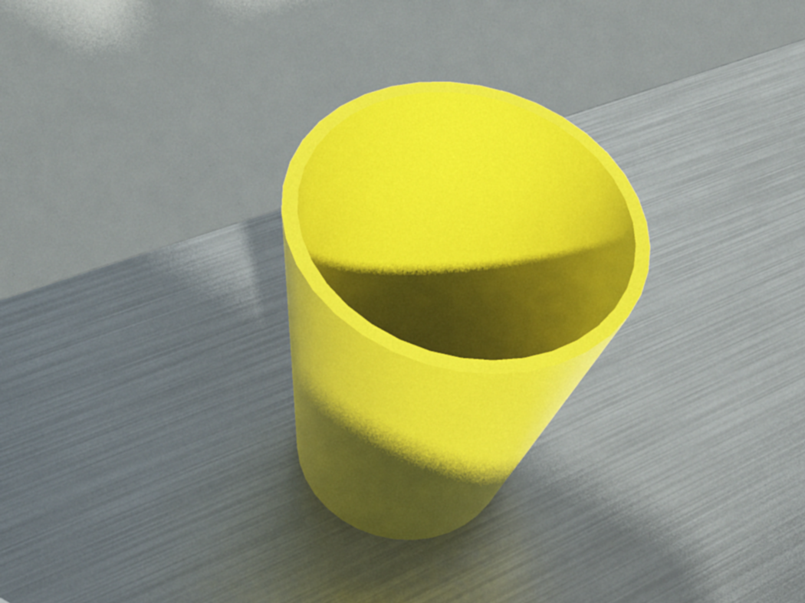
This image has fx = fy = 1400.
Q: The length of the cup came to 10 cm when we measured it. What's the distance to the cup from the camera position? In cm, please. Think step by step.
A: True size = 10.0 cm (as stated)
Opposite edges: (456, 83), (484, 507)
Size in pixels = sqrt((484 - 456)^2 + (507 - 83)^2) = 425 px
Depth = focal length * true size / size in pixels = 1400 * 10.0 / 425 = 32.9 cm
